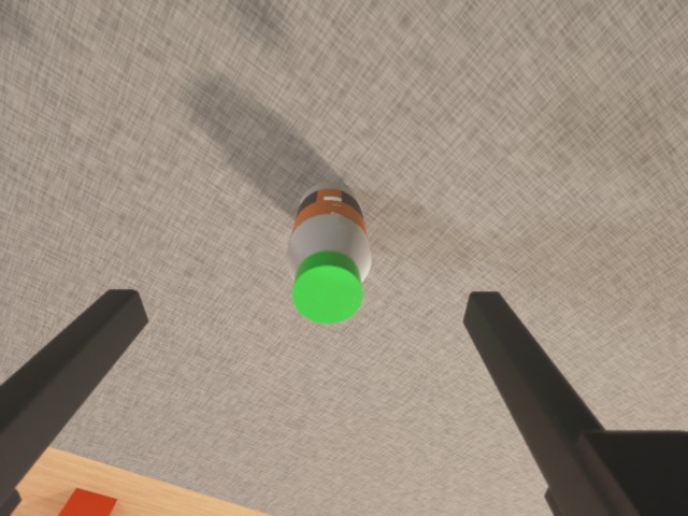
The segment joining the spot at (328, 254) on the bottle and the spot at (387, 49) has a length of 4.8 inches.
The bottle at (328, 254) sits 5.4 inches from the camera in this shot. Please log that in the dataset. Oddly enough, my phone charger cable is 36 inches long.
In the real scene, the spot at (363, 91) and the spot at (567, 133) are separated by 5.1 inches, point to point.
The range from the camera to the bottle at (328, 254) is 5.4 inches.
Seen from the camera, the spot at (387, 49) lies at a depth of 6.9 inches.
